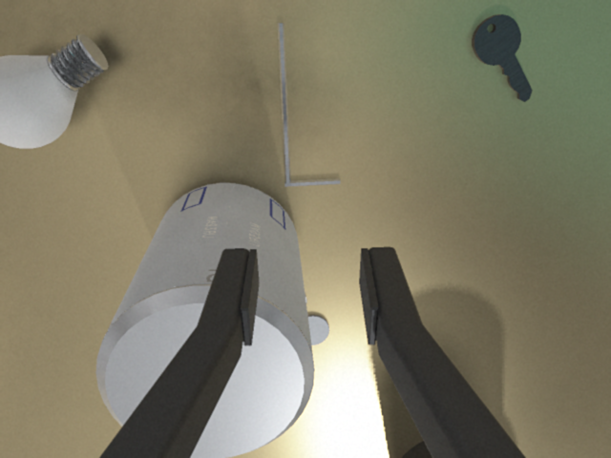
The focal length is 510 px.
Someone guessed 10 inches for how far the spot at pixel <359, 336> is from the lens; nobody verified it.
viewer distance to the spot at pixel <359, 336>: 12 inches
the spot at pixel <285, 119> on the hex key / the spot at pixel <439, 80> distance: 3 inches
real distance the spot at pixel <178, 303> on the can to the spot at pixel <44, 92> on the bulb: 4 inches
